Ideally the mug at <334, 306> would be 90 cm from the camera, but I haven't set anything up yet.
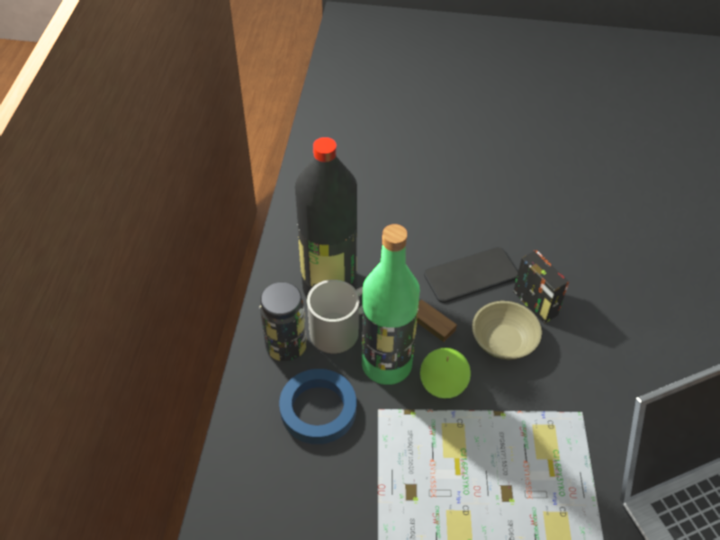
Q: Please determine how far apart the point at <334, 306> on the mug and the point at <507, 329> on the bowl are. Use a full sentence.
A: Taking depth into account, the point at <334, 306> on the mug and the point at <507, 329> on the bowl are 27.1 cm apart.
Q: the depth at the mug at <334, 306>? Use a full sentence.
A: The mug at <334, 306> is at a depth of 133.5 cm.
